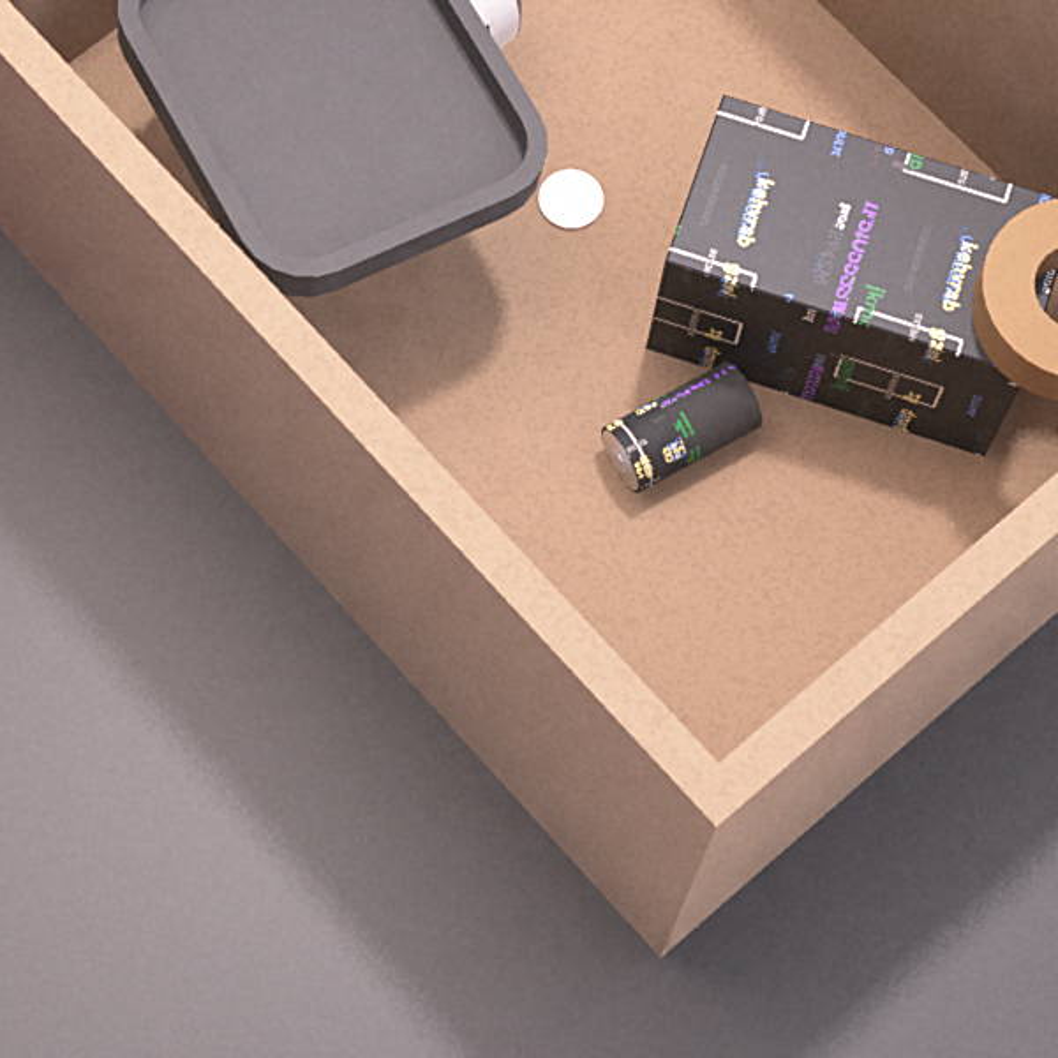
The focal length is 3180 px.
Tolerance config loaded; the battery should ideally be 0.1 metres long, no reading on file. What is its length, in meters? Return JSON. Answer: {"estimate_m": 0.05}
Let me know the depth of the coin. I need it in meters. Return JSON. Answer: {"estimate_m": 1.15}
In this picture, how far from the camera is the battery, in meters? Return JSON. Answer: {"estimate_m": 1.09}
